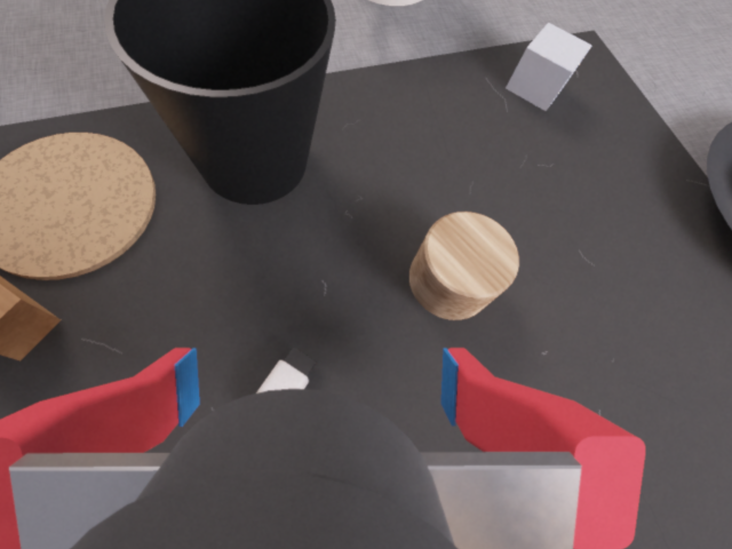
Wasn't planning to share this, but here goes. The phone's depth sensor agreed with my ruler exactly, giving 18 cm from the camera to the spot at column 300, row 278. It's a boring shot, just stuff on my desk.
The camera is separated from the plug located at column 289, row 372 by 15.3 cm.
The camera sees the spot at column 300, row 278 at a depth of 18 cm.
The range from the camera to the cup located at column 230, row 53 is 17.8 cm.
